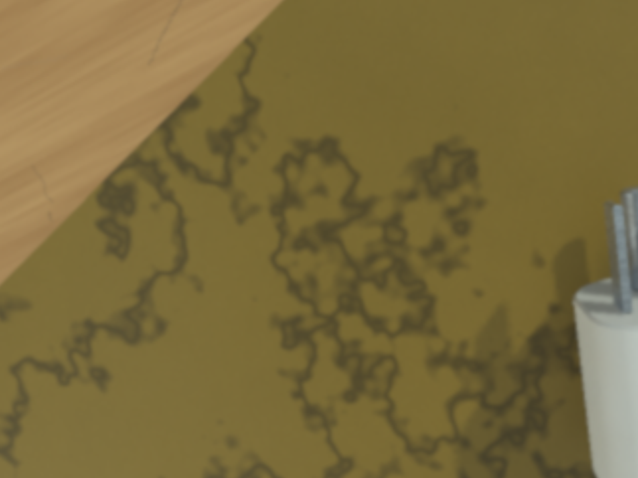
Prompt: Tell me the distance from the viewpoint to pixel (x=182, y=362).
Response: 0.172 m

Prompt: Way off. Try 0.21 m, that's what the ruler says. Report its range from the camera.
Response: 0.21 m

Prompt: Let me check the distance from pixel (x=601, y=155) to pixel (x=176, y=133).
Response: 0.102 m

